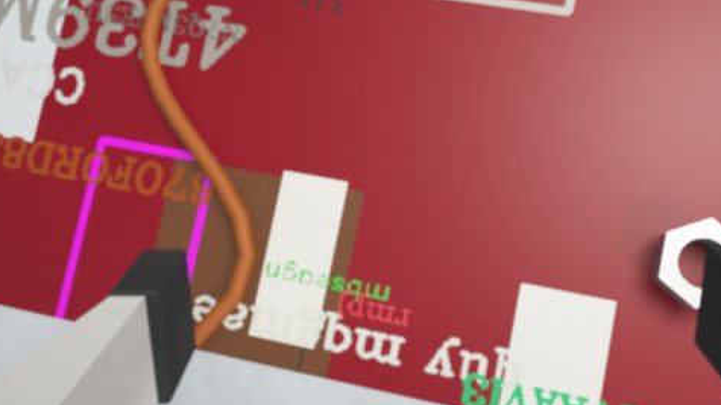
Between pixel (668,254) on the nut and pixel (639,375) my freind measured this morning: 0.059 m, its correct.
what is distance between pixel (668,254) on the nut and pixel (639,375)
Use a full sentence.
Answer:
The segment joining pixel (668,254) on the nut and pixel (639,375) has a length of 0.059 m.
